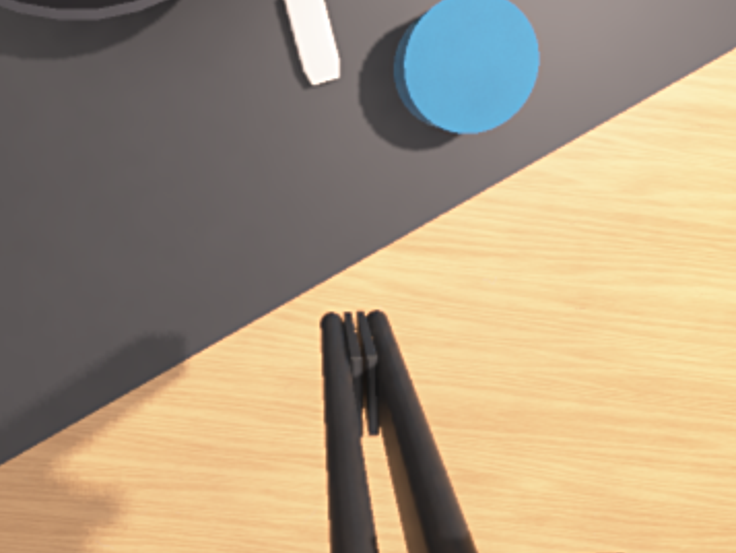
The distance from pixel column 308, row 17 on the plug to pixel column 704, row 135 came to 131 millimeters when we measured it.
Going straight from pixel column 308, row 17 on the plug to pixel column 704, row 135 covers 131 millimeters.
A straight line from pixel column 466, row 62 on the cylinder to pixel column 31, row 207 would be 142 millimeters long.
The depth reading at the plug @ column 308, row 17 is 187 millimeters.
